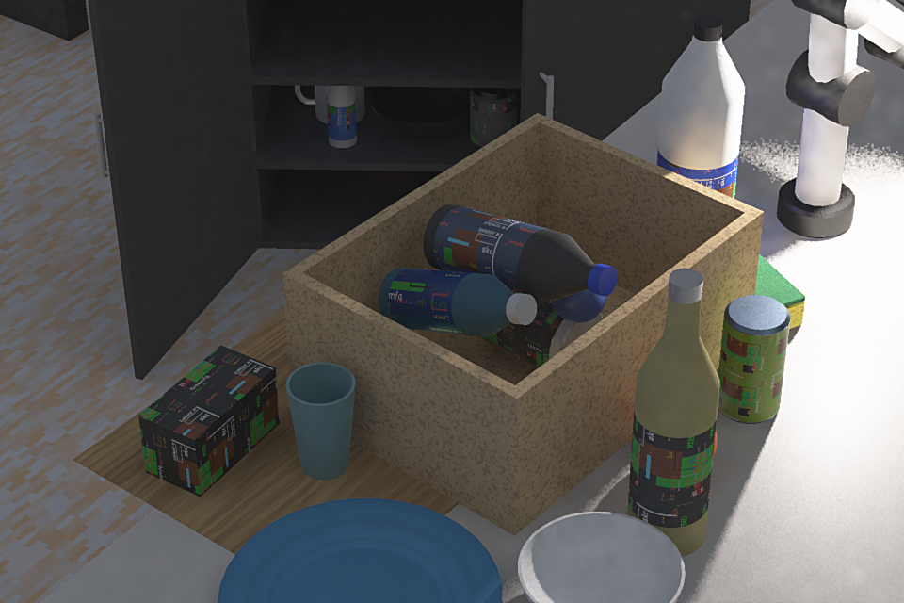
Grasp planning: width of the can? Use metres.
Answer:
~0.06 m
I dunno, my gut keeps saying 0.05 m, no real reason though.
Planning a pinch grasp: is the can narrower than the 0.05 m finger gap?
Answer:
no
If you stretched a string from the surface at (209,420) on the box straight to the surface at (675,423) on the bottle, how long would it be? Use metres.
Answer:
~0.46 m
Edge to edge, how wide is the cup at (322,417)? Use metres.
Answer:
~0.06 m
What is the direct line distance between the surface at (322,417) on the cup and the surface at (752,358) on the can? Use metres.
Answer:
~0.44 m
